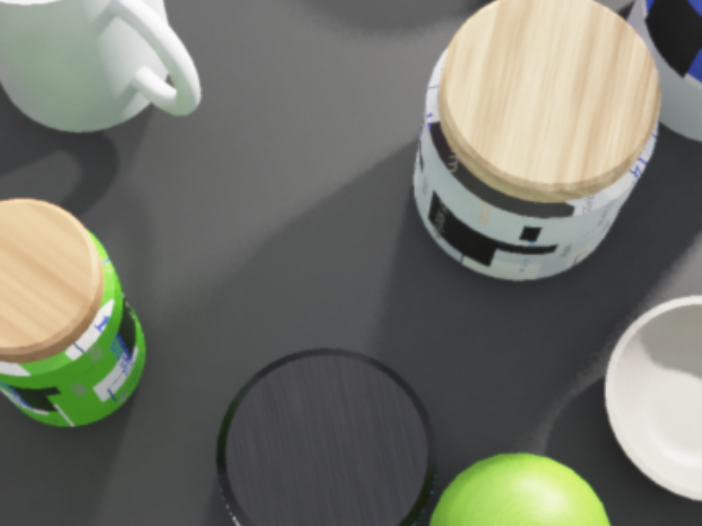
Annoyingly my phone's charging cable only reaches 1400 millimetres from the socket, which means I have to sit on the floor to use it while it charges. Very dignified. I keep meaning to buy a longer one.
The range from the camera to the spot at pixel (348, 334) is 541 millimetres.
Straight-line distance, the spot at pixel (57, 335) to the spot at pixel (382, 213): 179 millimetres.
